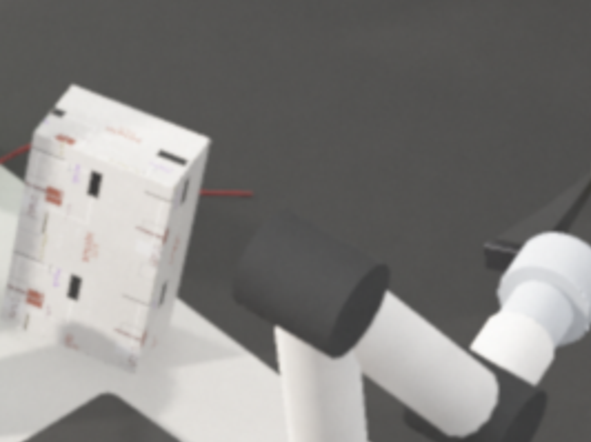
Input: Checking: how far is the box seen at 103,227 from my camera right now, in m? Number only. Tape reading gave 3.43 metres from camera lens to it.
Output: 3.43
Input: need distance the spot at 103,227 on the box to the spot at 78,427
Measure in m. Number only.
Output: 0.17
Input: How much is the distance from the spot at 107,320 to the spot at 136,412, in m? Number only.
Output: 0.08
